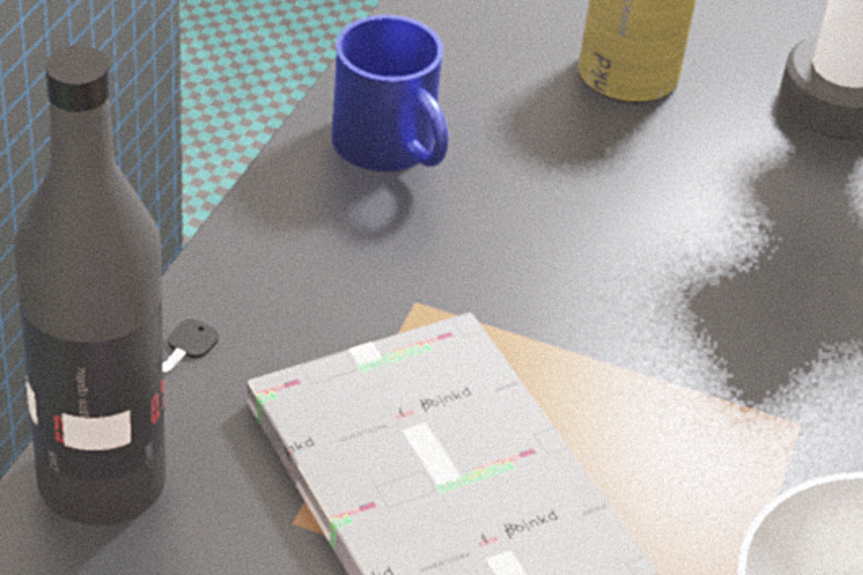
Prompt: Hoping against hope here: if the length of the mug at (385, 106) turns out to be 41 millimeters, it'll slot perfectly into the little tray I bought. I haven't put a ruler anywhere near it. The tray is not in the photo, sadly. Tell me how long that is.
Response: around 107 millimeters

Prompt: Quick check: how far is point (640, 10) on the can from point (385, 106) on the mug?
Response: around 195 millimeters

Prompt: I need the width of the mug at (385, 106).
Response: around 71 millimeters

